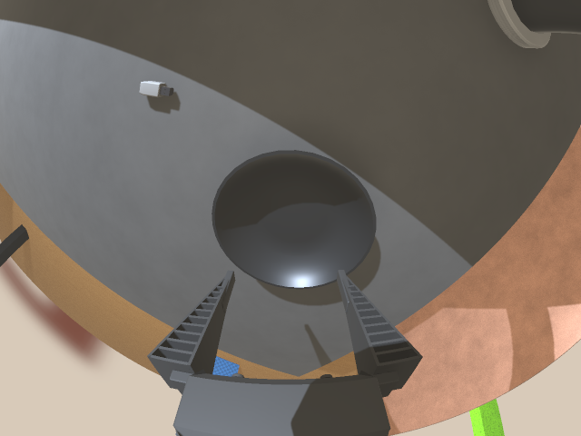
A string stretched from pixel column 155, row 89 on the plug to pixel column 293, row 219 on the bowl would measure 19 cm.
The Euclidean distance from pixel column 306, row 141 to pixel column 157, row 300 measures 39 cm.
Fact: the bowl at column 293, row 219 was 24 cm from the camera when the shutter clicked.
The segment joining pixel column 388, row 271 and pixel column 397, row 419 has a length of 49 cm.
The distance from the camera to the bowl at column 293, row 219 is 24 cm.
